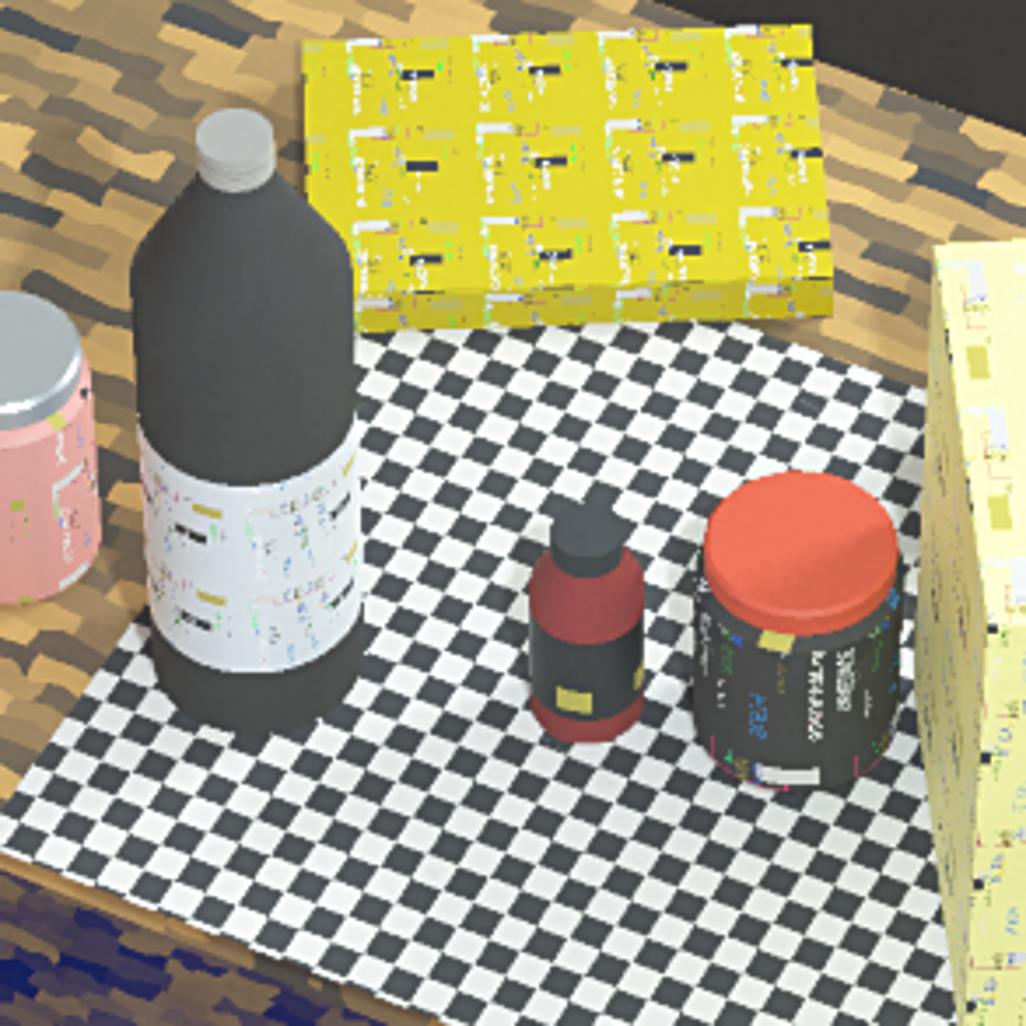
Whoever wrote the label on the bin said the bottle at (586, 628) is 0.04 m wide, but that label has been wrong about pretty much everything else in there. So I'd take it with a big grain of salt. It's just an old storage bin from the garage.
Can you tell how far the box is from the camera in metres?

2.95 m.

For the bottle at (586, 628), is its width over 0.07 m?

No.

